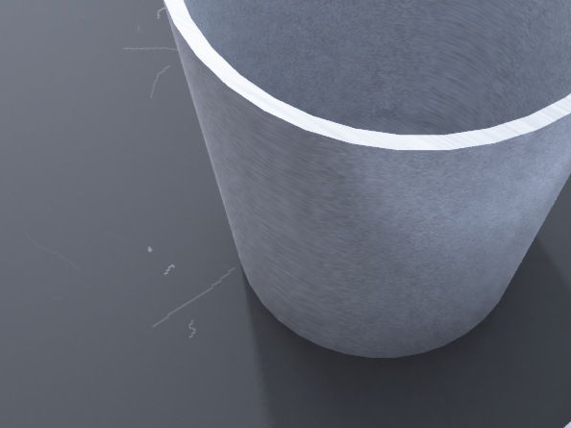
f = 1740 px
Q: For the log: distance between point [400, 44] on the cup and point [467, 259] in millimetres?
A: 71
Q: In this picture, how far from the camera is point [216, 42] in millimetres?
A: 346
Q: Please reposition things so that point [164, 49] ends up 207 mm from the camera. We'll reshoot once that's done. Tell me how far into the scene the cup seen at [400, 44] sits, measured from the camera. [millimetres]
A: 383
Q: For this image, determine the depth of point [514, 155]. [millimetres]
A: 290
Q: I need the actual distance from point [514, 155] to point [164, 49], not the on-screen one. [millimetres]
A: 146
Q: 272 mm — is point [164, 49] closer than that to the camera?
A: no
